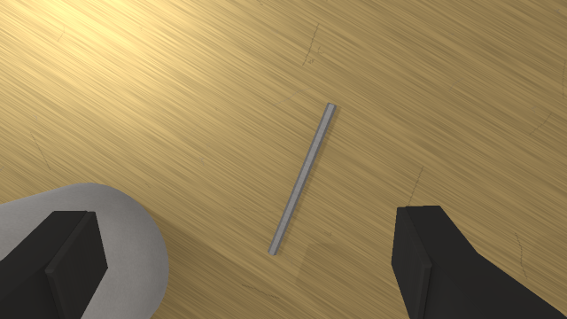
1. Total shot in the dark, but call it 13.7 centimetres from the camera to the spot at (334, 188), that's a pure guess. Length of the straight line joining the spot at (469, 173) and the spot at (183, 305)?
About 12.8 centimetres
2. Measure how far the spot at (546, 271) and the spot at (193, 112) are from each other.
About 14.7 centimetres
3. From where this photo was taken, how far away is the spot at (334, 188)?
About 17.7 centimetres
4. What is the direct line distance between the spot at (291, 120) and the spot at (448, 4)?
About 7 centimetres
